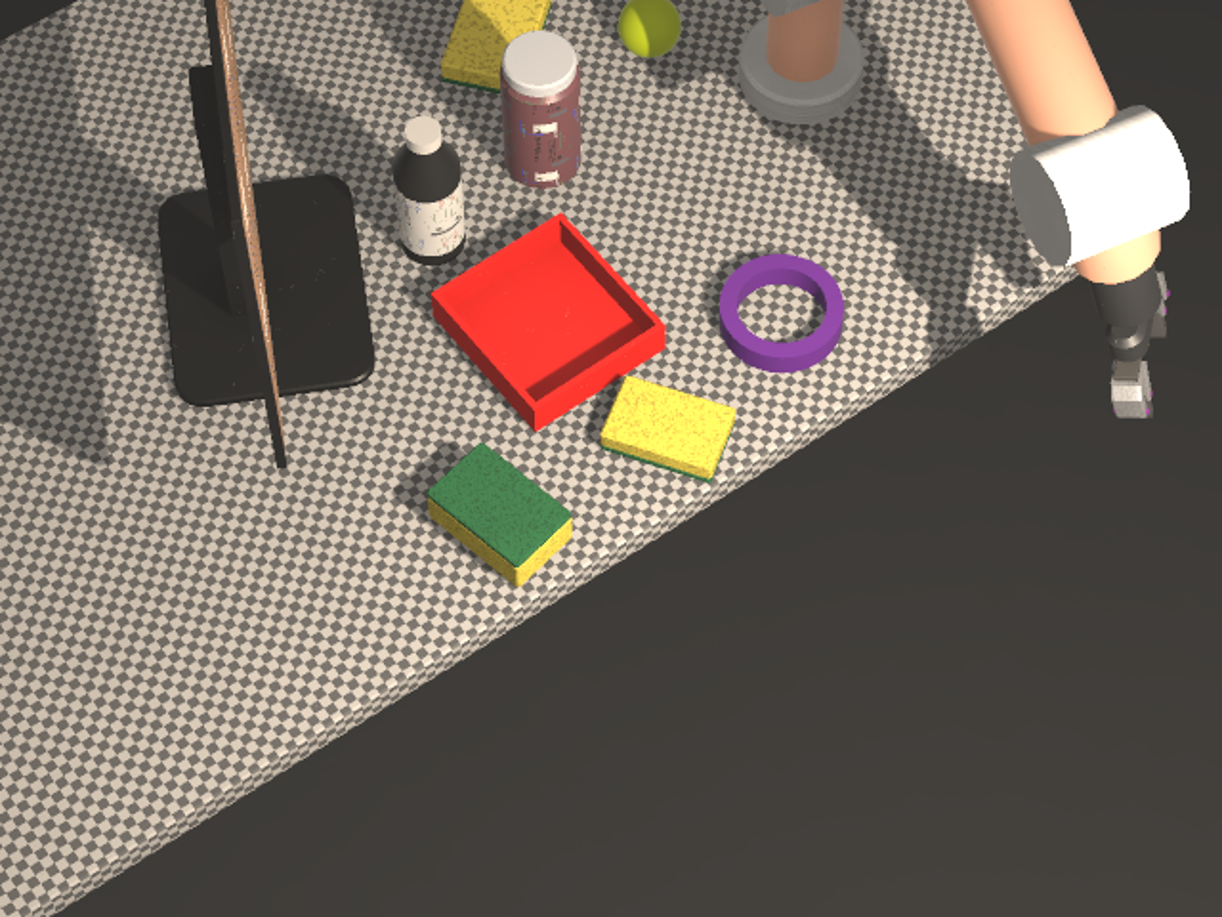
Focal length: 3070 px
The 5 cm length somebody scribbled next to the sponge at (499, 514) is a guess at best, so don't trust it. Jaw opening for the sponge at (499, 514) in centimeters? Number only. 7
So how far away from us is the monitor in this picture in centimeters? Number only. 264
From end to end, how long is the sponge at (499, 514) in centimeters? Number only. 11
